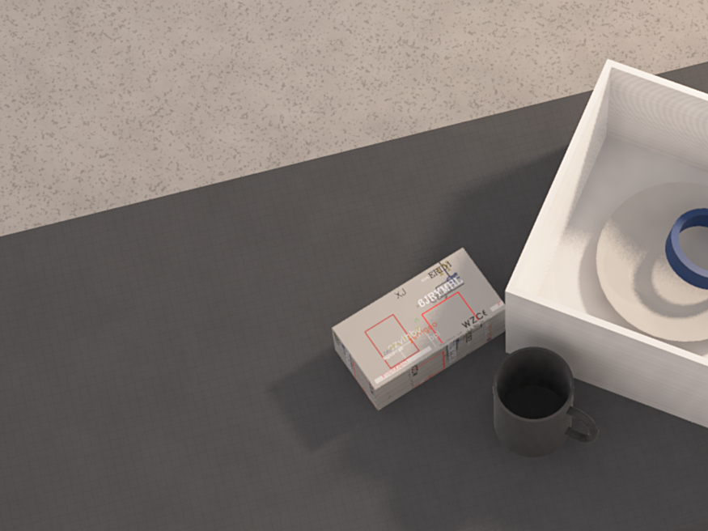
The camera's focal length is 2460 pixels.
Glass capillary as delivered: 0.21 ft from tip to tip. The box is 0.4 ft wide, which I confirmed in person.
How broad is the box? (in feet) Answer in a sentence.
You said it's 0.4 ft.

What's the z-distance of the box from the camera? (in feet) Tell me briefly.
Depth: 10.4 ft.

